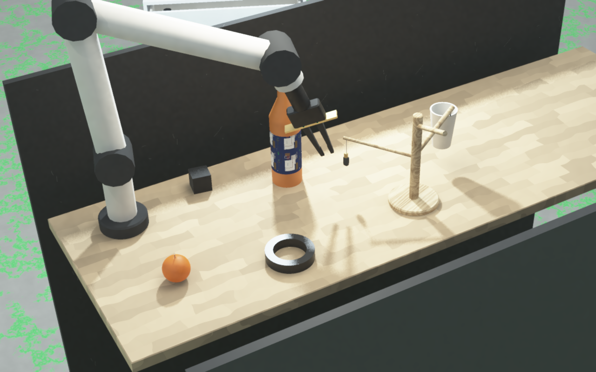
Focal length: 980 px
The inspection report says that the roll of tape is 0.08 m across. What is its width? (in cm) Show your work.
Physical span ≈ 8.0 cm (from the question)
So the width is 8.0 cm.
